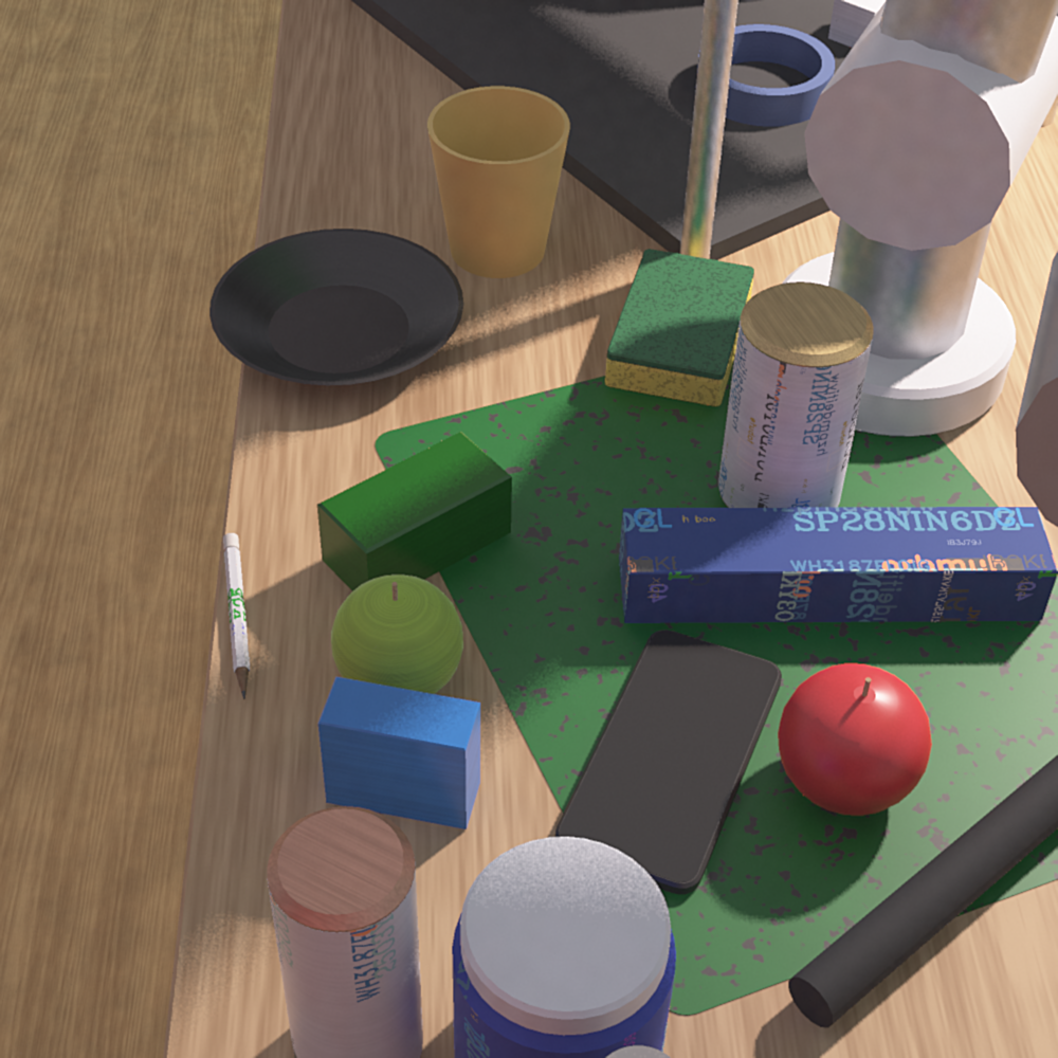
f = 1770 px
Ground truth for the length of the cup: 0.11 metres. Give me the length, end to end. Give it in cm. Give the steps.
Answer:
Real size ≈ 11.0 cm (given)
Answer: 11.0 cm
